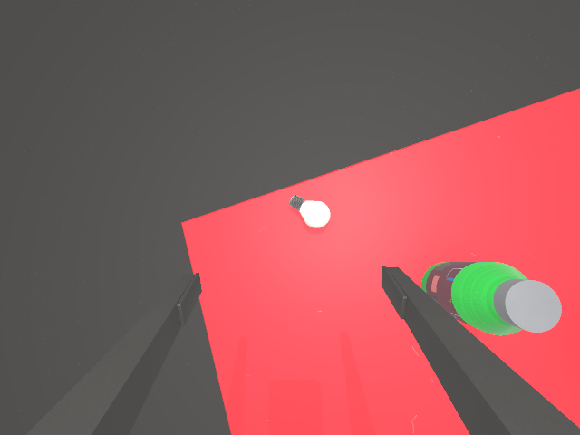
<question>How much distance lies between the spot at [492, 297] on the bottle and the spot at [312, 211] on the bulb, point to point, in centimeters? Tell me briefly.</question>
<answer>About 16 centimetres.</answer>
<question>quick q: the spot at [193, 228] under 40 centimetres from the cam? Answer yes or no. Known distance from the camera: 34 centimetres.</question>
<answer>yes</answer>
